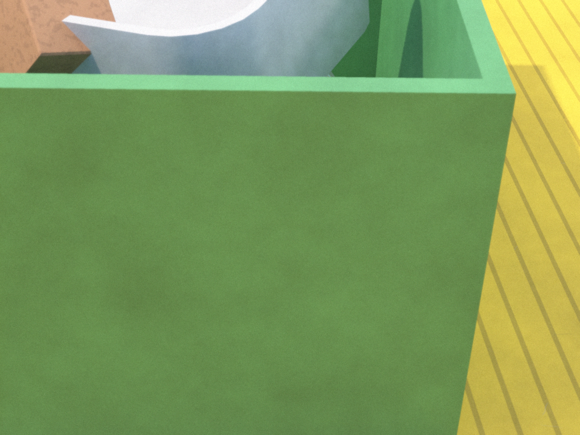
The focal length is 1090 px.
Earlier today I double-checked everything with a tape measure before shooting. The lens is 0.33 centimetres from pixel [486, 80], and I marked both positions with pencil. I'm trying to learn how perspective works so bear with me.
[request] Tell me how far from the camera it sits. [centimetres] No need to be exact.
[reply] Roughly 37 centimetres. The 0.33 centimetres figure must have the wrong number or unit.
